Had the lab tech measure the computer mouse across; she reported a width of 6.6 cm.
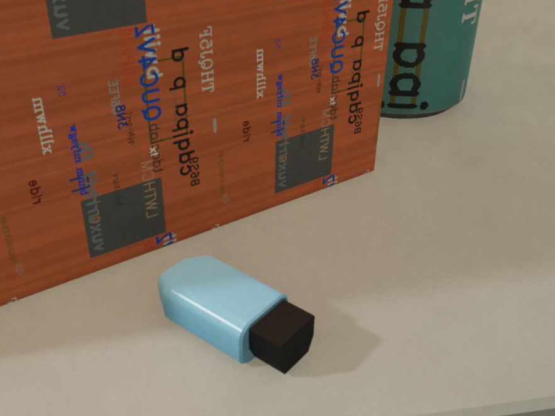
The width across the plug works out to 2.1 cm.
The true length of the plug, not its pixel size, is 4.4 cm.
